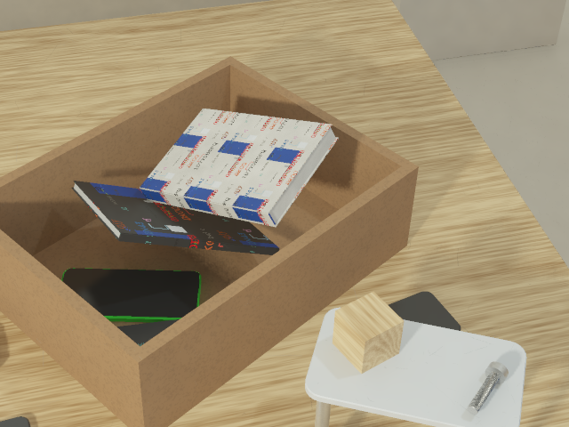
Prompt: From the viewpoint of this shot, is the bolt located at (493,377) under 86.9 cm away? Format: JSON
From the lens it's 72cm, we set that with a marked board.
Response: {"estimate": true}

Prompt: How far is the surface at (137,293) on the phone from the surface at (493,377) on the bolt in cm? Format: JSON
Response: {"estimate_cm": 32.7}

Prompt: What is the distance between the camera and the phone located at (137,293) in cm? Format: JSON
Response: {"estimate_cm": 90.2}

